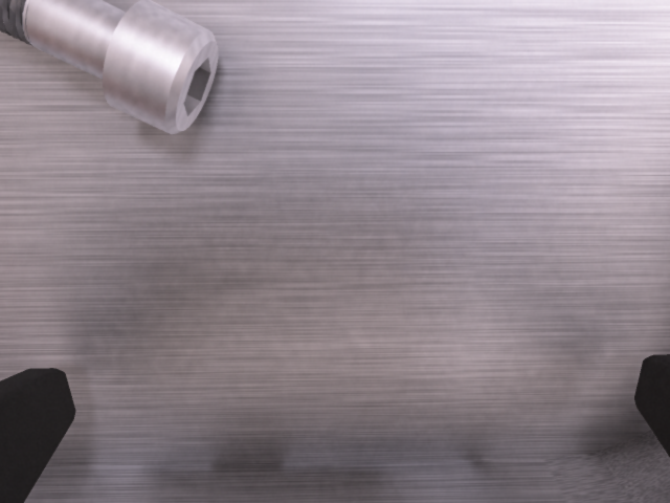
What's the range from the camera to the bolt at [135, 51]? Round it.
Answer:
Approx. 0.06 m.
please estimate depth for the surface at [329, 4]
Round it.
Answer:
Approx. 0.07 m.
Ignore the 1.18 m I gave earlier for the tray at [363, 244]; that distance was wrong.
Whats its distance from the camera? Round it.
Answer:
Approx. 0.08 m.
